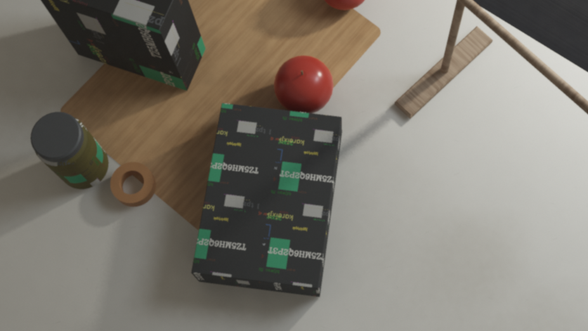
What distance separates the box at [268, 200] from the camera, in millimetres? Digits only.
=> 1114
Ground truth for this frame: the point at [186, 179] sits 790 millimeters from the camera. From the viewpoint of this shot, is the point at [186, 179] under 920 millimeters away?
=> yes
